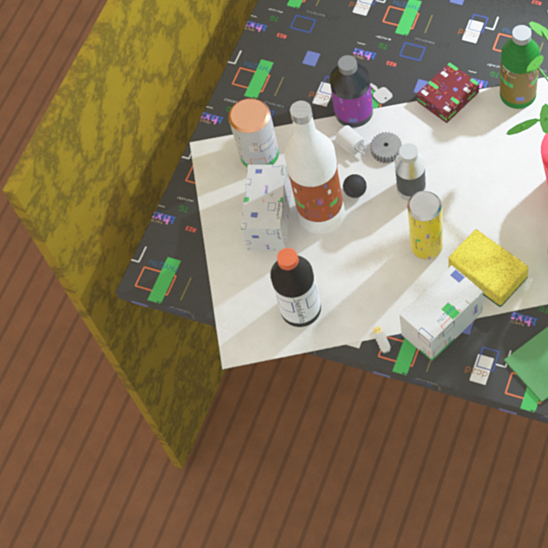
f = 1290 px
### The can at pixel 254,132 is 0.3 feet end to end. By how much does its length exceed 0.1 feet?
0.2 feet.

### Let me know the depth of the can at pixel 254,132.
~5.4 feet.

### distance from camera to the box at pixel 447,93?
~5.8 feet.

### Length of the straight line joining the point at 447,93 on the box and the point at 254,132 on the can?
~0.9 feet.

